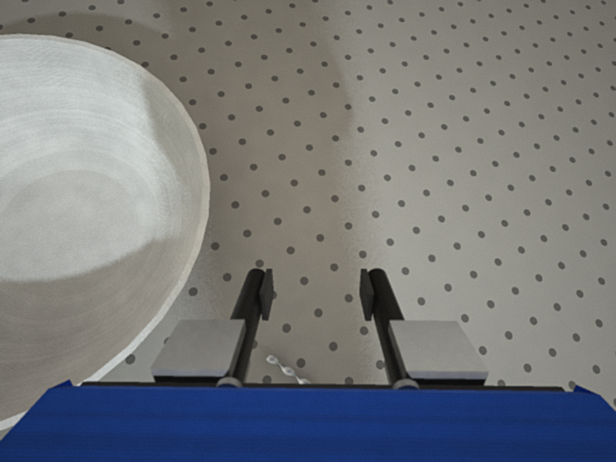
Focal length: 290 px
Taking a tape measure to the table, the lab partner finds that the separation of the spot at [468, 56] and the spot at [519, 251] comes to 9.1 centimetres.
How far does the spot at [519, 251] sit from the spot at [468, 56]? 9.1 centimetres
